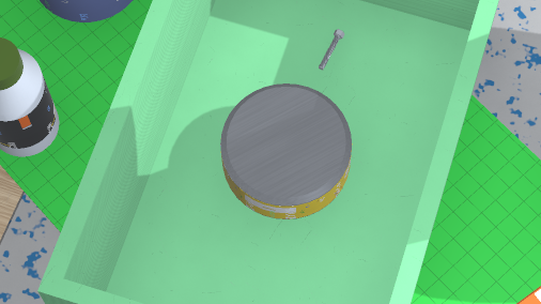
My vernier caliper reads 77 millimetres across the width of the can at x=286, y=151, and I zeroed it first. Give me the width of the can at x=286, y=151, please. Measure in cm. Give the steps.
Real size = 7.7 cm (as stated)
So the width is 7.7 cm.
